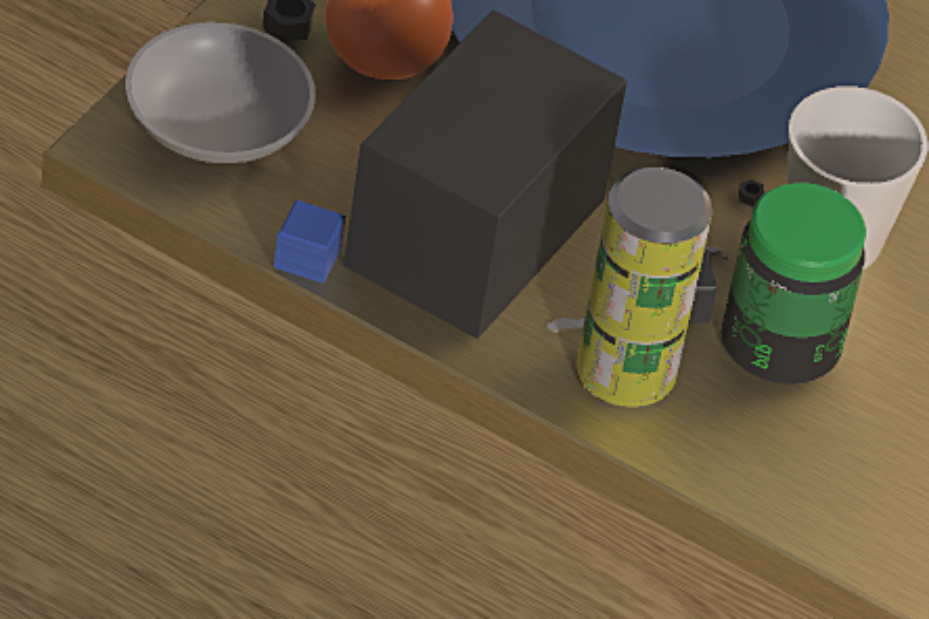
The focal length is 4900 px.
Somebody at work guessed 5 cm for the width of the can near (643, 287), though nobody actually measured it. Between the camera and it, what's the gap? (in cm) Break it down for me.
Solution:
True size ≈ 5.2 cm
Edges: (592, 277), (693, 297)
Size in pixels = √((693 - 592)² + (297 - 277)²) = 103 px
Distance from the camera = focal length × true size / size in pixels = 4900 × 5.2 / 103 = 247.4 cm
